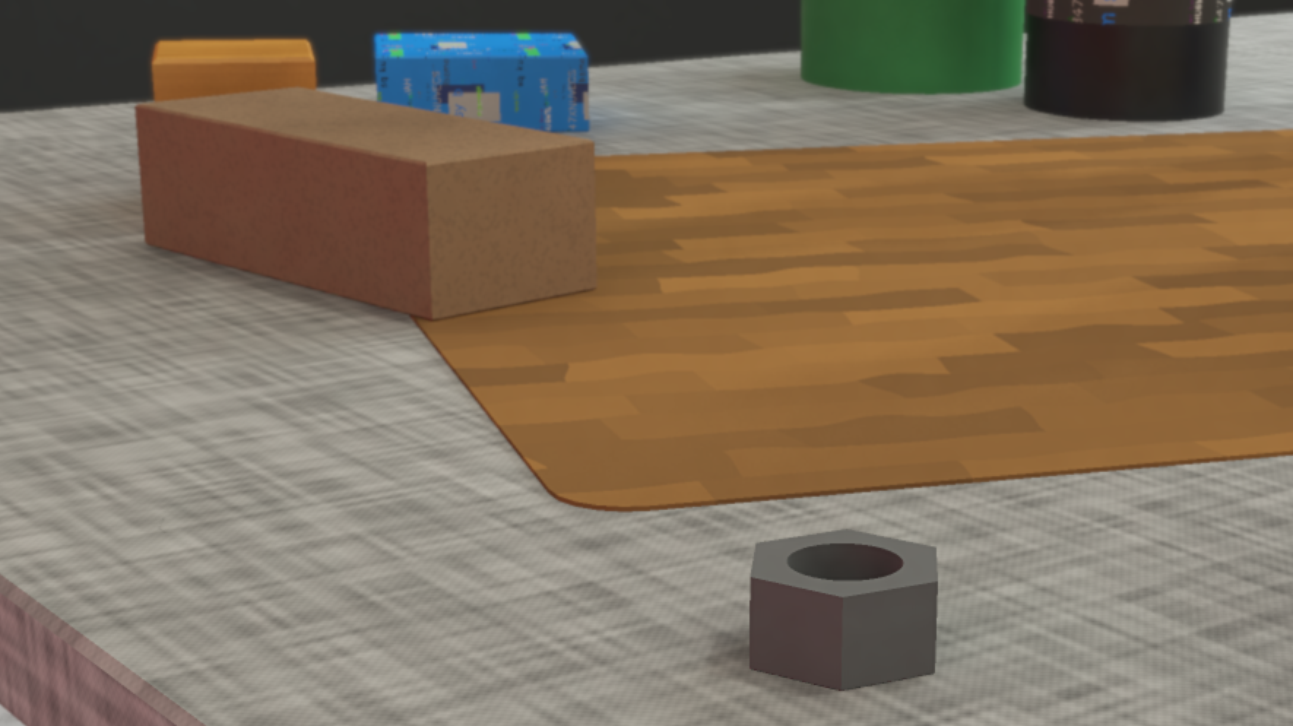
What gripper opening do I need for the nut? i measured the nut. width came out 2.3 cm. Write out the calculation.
Physical size ≈ 2.3 cm (as stated)
Answer: 2.3 cm
